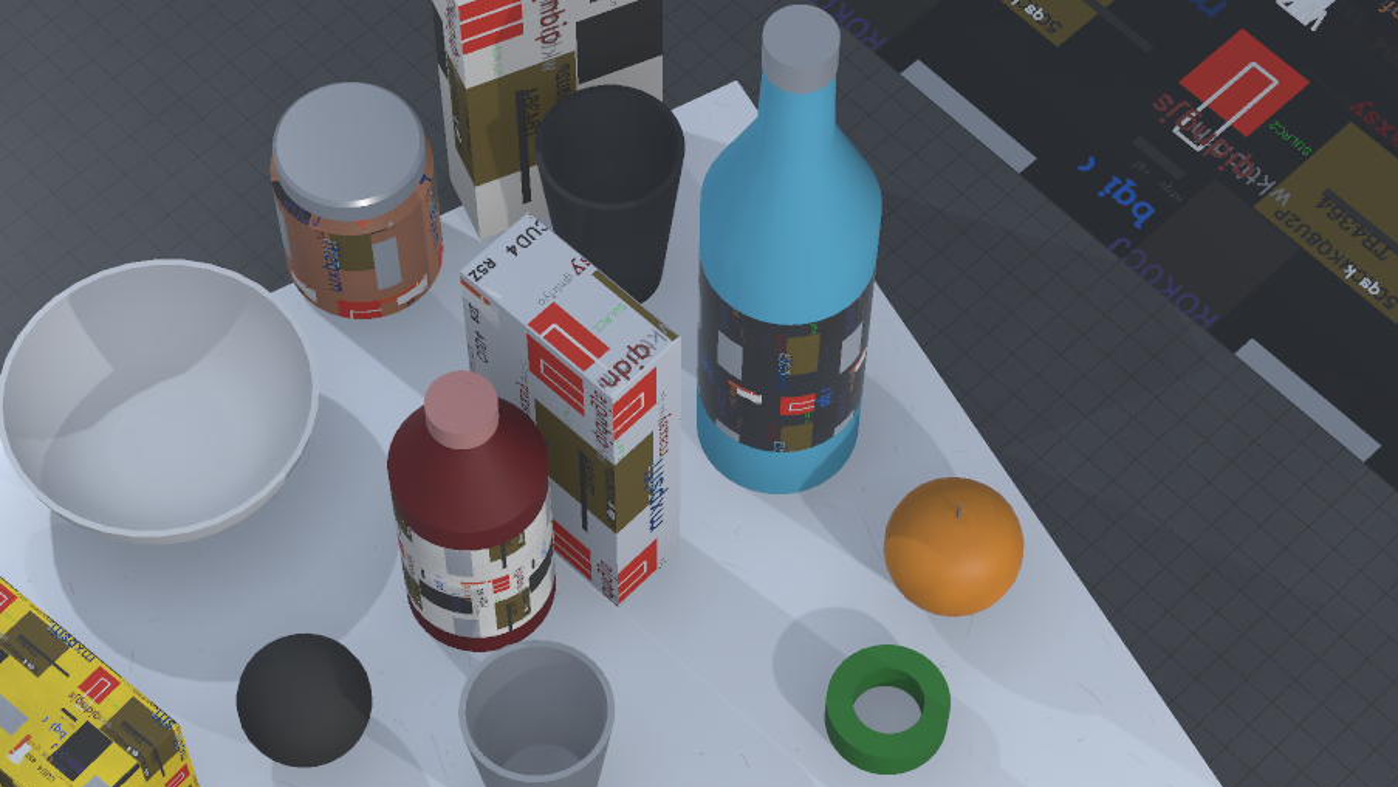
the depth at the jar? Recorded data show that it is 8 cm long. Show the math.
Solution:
Physical size ≈ 8.0 cm (from the question)
Edge pixels: (339, 82), (373, 317)
Size in the image = sqrt((373 - 339)^2 + (317 - 82)^2) = 237 px
Focal length ≈ 3260 px
Depth = focal length * physical size / size in the image = 3260 * 8.0 / 237 = 110.0 cm
